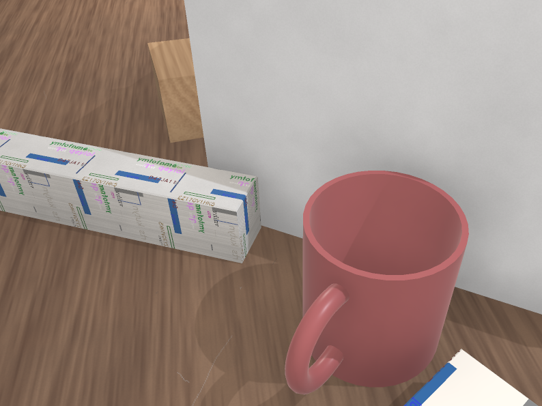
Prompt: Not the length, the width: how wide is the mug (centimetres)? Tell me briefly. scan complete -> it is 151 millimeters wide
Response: 15.1 centimeters

